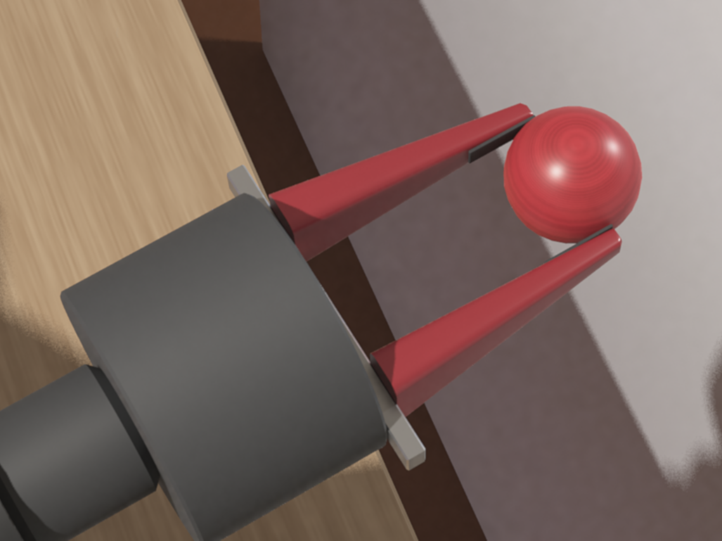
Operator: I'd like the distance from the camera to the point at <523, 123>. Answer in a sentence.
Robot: I'd estimate 59.1 centimeters.
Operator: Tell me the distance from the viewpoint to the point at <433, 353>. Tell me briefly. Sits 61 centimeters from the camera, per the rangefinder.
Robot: 61 centimeters from the camera.
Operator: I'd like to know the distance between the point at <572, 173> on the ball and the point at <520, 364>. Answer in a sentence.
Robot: It comes to 98.7 centimeters.
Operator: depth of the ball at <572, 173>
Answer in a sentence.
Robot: That's 62.5 centimeters.
